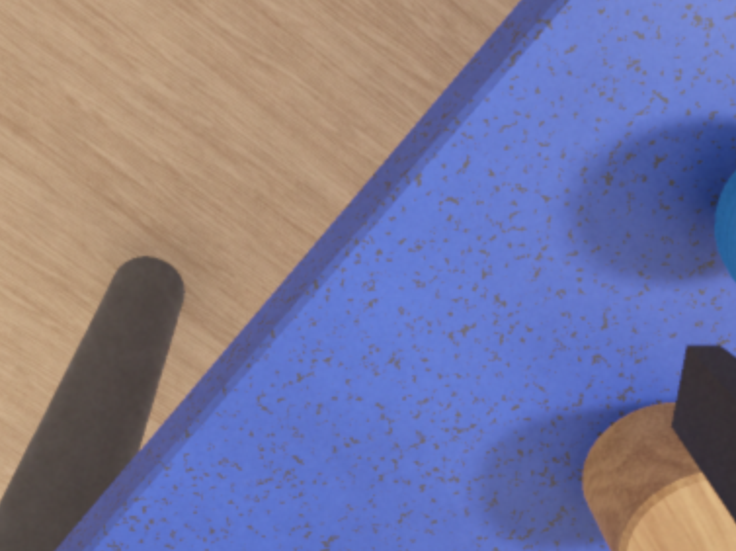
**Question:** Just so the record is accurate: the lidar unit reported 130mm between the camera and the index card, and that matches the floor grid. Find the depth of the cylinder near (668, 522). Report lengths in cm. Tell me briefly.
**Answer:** In camera coordinates, the cylinder near (668, 522) has a depth of 22.8 centimeters.

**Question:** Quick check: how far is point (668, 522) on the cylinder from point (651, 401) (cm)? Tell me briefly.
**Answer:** A straight line from point (668, 522) on the cylinder to point (651, 401) would be 3.7 centimeters long.

